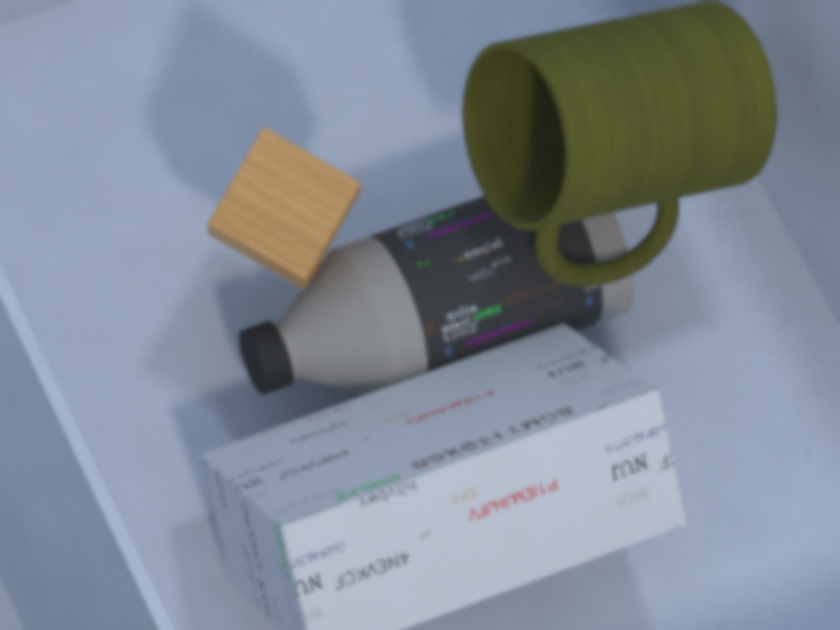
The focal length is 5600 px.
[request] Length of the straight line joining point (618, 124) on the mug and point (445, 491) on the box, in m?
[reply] That's roughly 0.17 metres.
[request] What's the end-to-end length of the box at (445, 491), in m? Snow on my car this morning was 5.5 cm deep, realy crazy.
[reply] Roughly 0.2 metres at its longest.
